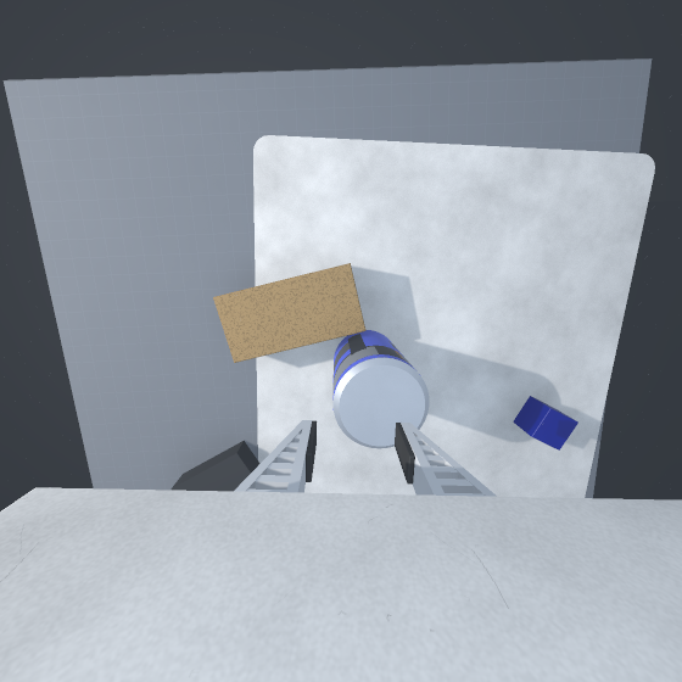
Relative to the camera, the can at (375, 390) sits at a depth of 20.8cm.
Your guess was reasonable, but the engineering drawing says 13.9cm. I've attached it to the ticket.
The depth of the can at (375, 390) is 13.9cm.
